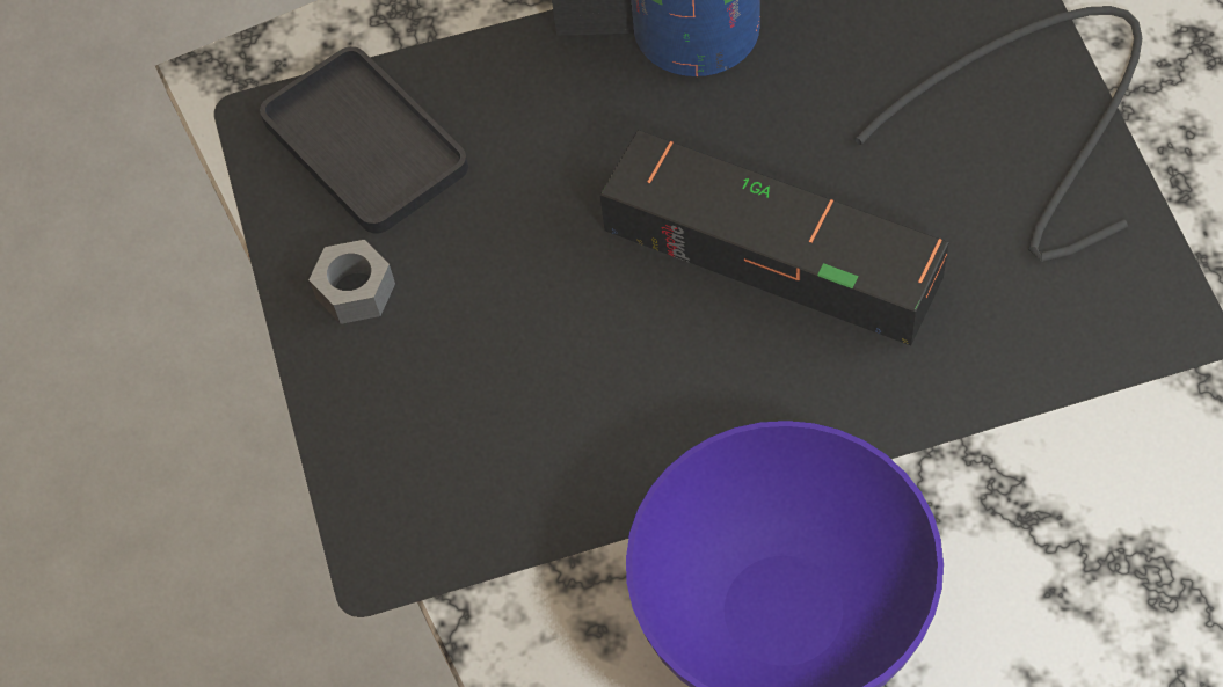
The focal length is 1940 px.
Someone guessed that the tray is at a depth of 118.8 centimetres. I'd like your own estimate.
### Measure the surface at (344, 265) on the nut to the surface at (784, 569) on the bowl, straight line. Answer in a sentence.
A straight line from the surface at (344, 265) on the nut to the surface at (784, 569) on the bowl would be 30.4 centimetres long.

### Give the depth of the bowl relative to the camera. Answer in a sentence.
The bowl is at a depth of 99.9 centimetres.

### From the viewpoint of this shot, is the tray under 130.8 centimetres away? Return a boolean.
true

